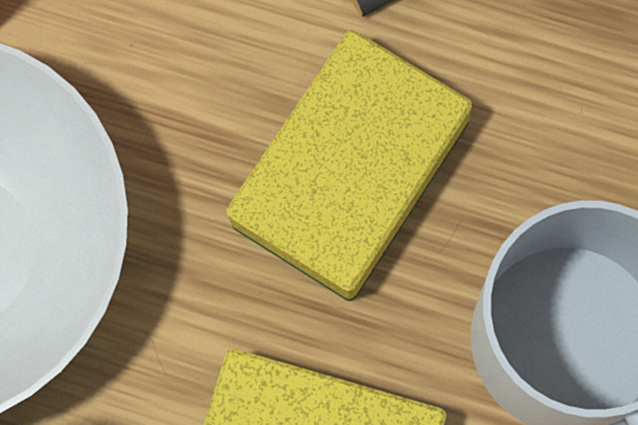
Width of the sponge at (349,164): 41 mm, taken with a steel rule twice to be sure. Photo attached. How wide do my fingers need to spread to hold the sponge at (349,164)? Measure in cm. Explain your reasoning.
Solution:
True size ≈ 4.1 cm (your figure)
So the width is 4.1 cm.
